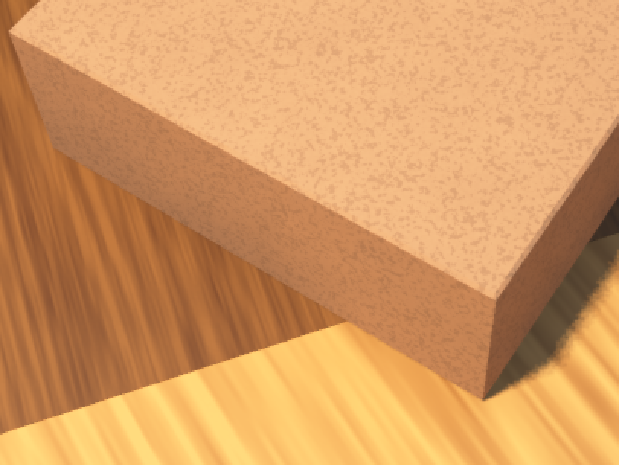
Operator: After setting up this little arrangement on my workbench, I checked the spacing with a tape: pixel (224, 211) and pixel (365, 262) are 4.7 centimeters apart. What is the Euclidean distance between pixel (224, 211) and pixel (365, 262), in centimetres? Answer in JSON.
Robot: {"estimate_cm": 4.7}
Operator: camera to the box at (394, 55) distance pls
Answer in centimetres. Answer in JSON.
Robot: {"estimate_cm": 32.3}
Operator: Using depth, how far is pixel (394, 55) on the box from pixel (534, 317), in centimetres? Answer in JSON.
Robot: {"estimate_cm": 7.8}
